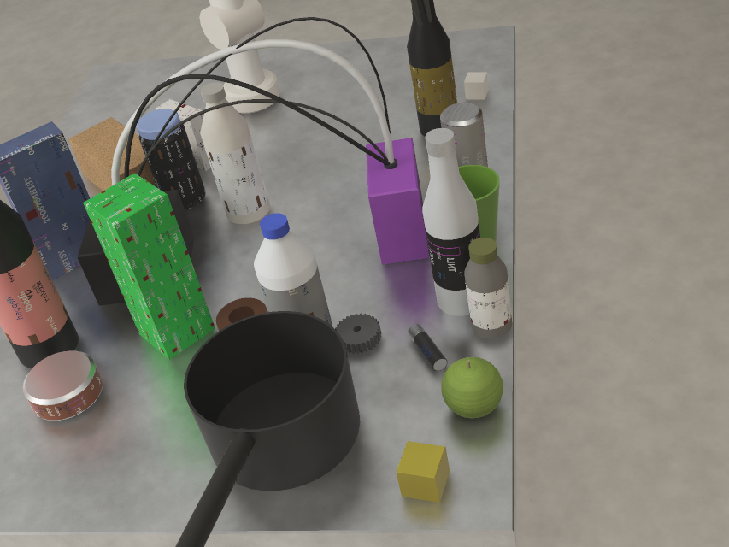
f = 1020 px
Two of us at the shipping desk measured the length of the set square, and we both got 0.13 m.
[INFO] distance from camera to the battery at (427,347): 1.136 m
